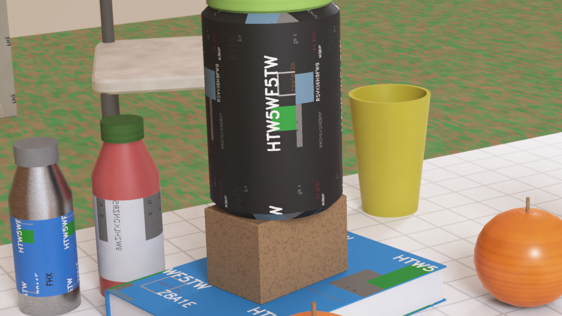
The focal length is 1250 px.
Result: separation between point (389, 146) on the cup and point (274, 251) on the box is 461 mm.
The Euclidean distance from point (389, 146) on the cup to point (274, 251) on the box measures 461 mm.
